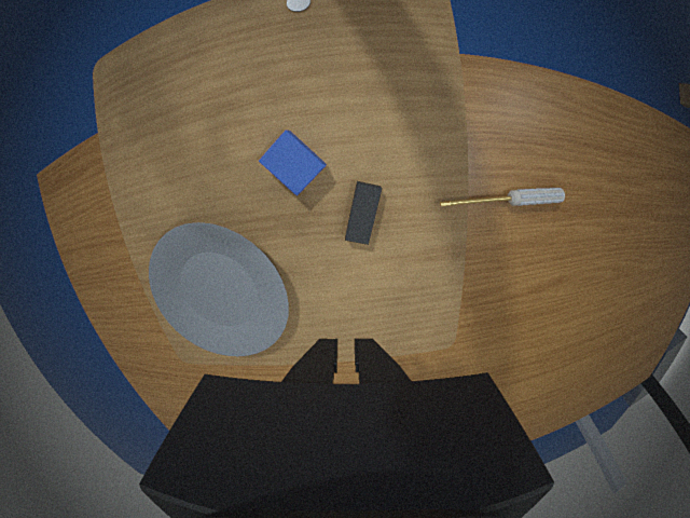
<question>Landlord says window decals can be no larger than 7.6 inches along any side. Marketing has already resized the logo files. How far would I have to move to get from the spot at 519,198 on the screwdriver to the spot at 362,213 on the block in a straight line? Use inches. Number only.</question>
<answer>6.3</answer>
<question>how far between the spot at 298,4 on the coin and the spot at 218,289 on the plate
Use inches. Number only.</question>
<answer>12.1</answer>
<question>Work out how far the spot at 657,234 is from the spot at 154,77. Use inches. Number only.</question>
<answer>30.5</answer>
